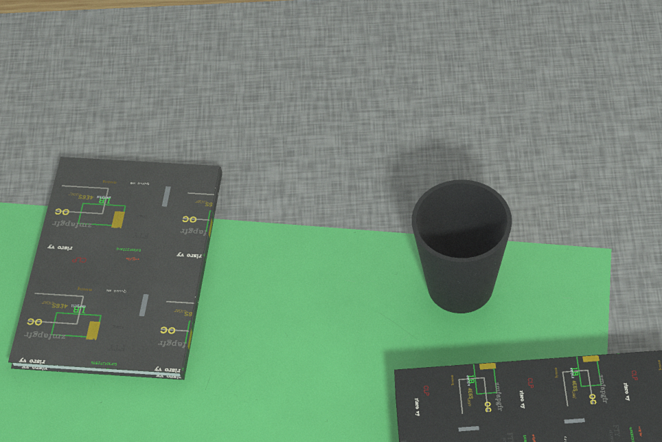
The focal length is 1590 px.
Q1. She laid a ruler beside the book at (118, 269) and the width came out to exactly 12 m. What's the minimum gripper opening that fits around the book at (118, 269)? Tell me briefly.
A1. It looks closer to 12 centimeters, so I'd double-check that 12 m.

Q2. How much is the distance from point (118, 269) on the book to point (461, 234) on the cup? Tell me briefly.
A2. 23.8 centimeters

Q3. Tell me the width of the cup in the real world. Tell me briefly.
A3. 6.2 centimeters

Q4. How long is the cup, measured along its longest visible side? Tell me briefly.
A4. Approximately 9 centimeters.

